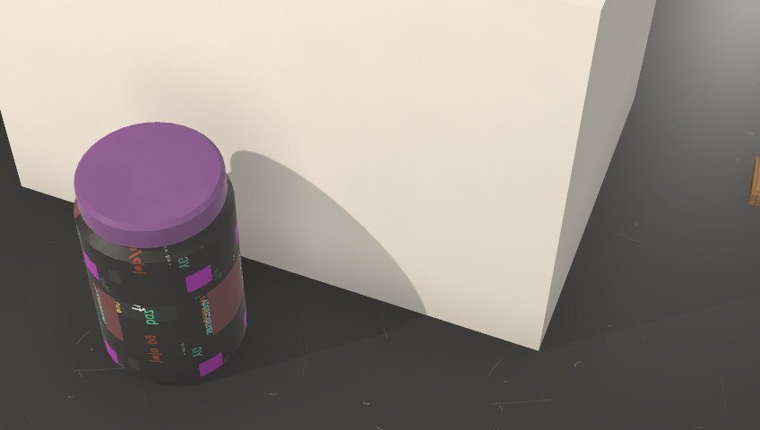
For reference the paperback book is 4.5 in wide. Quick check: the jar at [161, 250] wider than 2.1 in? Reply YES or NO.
YES
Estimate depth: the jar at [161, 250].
22.3 in
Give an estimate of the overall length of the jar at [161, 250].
5.1 in
